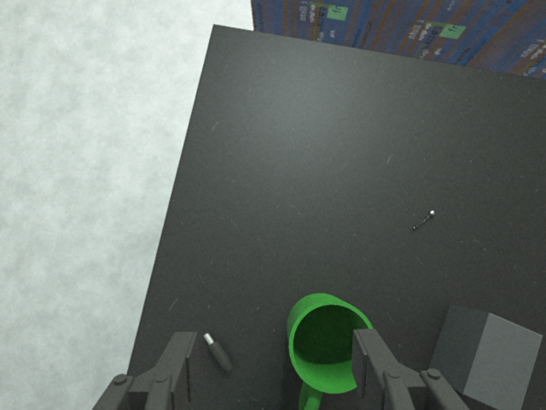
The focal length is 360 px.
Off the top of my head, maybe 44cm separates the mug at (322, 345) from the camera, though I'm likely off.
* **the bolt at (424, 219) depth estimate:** 36.8cm
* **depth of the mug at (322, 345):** 34.9cm
